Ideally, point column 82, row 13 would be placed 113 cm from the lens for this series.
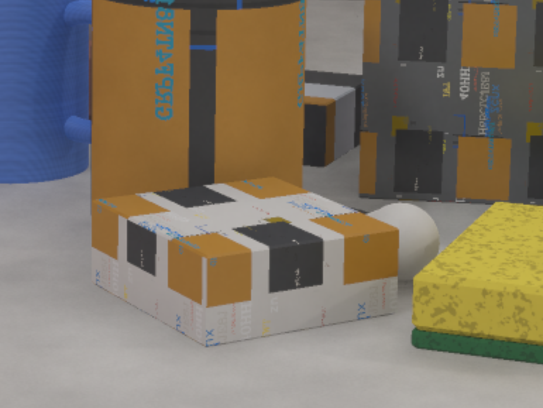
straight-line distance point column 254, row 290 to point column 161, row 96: 11 cm
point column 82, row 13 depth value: 86 cm
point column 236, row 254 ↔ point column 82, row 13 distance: 22 cm
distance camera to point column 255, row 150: 77 cm
